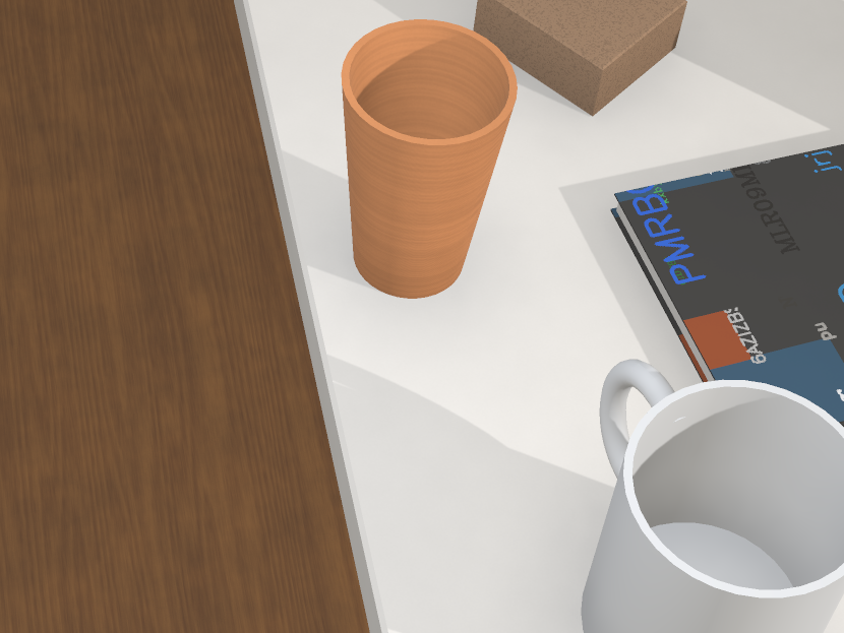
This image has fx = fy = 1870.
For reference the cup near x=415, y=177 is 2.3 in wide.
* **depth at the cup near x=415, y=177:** 27.3 in.
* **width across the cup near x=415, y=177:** 2.3 in.
